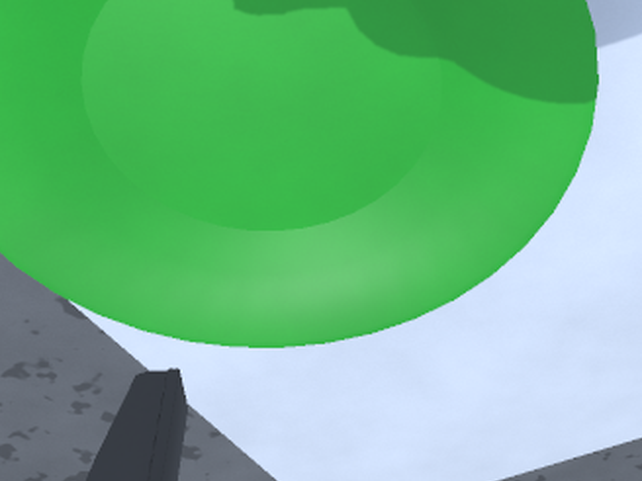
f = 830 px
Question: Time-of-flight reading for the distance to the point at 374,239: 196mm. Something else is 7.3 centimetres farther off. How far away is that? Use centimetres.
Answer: 26.9 centimetres

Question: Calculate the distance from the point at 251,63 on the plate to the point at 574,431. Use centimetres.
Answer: 17.3 centimetres

